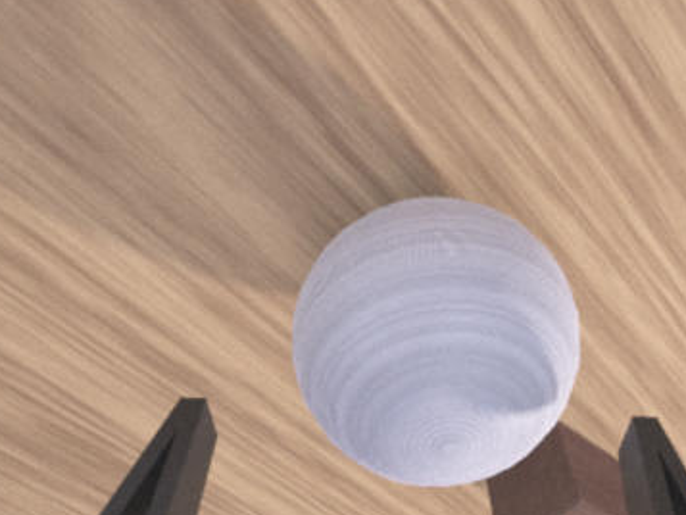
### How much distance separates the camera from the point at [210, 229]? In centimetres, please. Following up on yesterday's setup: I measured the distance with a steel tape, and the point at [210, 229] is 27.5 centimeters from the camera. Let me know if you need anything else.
27.5 centimeters

